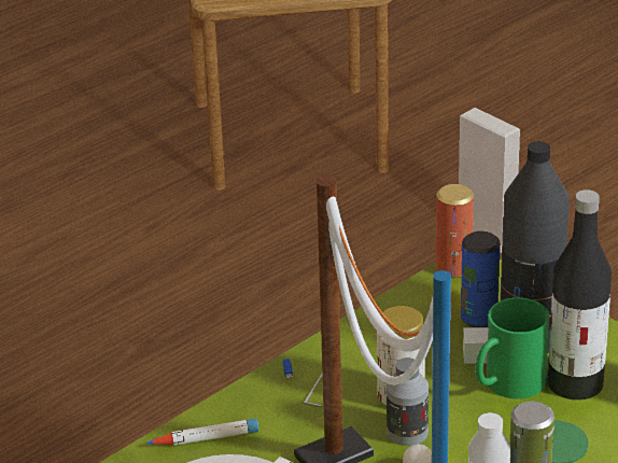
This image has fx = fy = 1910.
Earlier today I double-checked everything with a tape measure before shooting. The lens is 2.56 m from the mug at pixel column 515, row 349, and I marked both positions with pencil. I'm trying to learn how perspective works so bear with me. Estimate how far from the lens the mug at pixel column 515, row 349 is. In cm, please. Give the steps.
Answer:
Distance from the camera = 256.0 cm (as stated)
Answer: 256.0 cm
